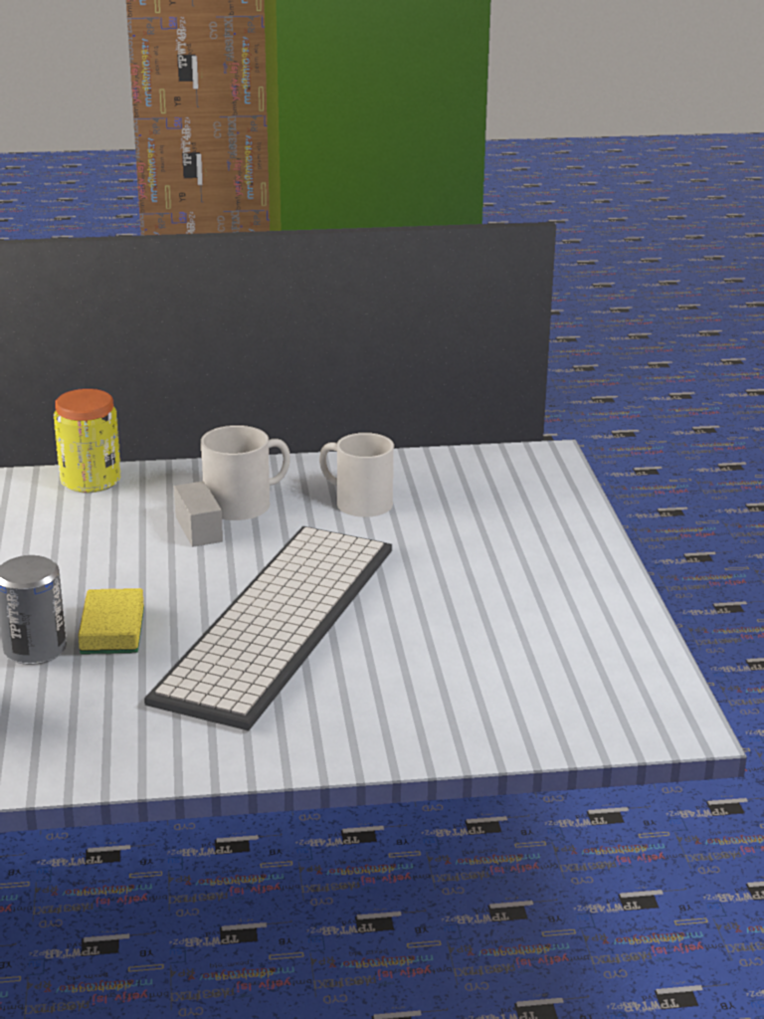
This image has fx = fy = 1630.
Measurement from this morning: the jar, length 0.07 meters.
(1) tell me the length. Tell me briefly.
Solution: No need to estimate: it's 0.07 meters.
